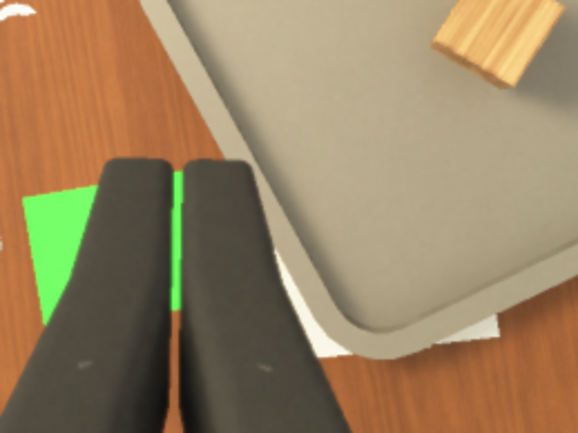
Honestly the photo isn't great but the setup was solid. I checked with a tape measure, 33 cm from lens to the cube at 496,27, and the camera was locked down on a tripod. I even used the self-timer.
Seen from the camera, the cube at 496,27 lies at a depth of 33 cm.
